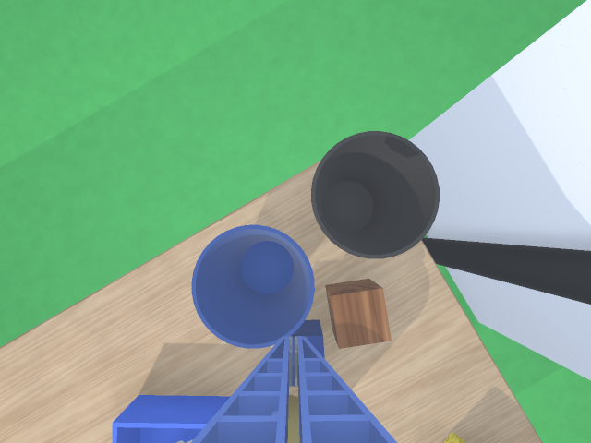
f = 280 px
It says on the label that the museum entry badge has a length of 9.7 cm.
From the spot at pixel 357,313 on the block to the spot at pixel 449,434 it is 18.8 cm.
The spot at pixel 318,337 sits 25.9 cm from the camera.
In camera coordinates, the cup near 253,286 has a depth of 30.1 cm.
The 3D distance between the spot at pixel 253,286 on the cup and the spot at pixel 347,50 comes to 121.3 cm.
